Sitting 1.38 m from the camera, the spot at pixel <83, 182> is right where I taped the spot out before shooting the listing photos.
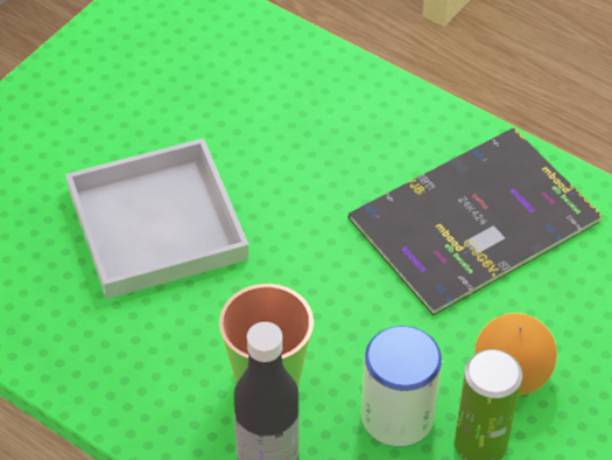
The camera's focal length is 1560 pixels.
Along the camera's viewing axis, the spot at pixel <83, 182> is 1.38 m out.
